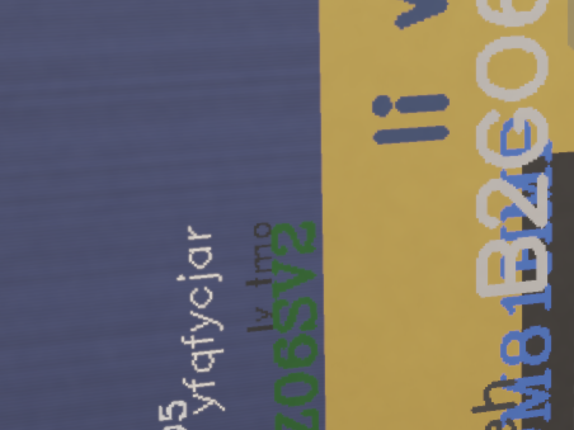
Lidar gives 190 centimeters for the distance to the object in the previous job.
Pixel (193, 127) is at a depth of 21.8 centimeters.
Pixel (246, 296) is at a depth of 22.6 centimeters.
